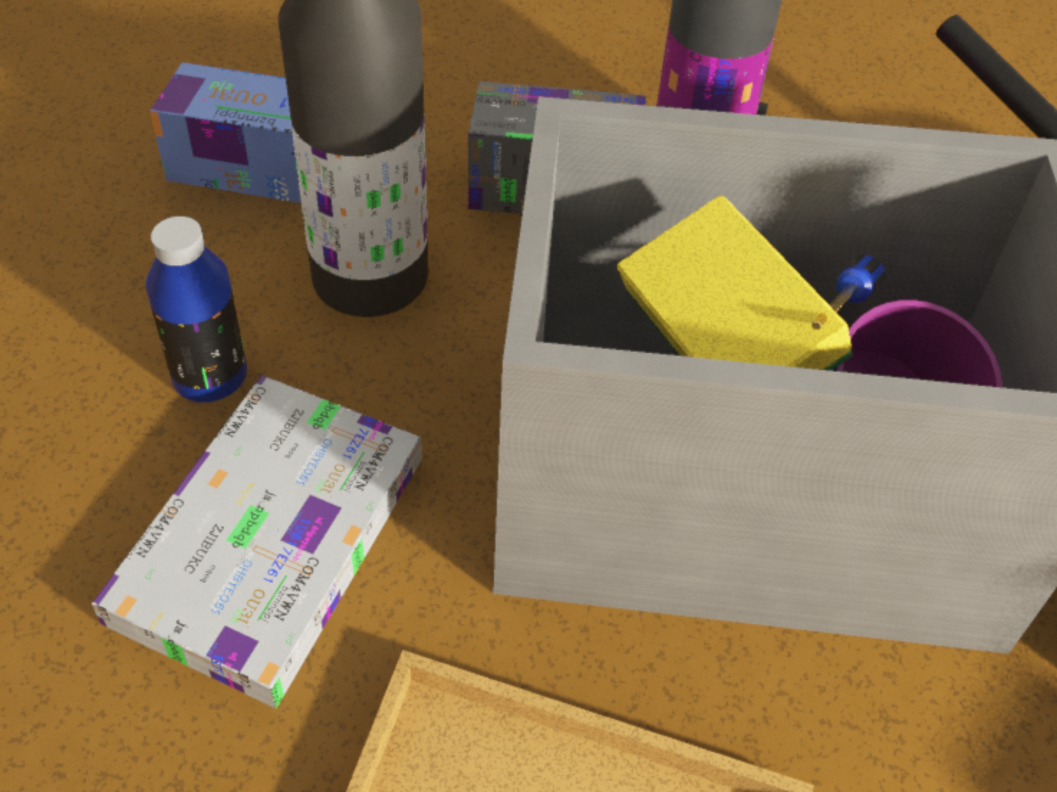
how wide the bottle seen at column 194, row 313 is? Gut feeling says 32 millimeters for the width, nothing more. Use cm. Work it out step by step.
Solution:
Depth ≈ 75.6 cm
Edge pixels: (153, 317), (233, 300)
Size in the image = sqrt((233 - 153)^2 + (317 - 300)^2) = 82 px
Focal length ≈ 1190 px
Real size = depth * size in the image / focal length = 75.6 * 82 / 1190 = 5.2 cm
